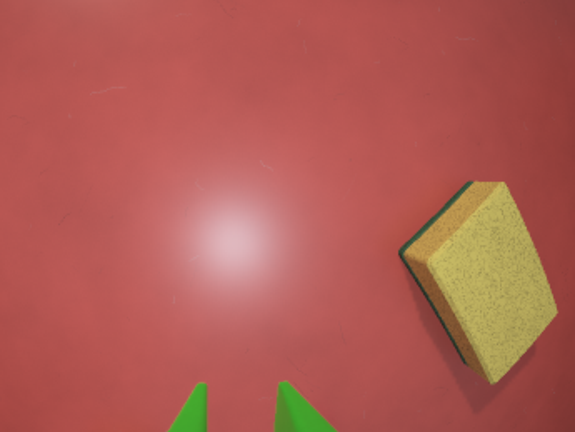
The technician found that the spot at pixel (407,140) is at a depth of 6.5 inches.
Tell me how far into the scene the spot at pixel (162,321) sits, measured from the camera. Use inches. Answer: About 5.9 inches.
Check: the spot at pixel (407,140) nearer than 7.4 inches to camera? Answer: Yes.
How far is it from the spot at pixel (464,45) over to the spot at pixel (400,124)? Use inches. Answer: About 2.3 inches.
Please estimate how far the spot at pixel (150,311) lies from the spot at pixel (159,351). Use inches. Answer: About 0.7 inches.
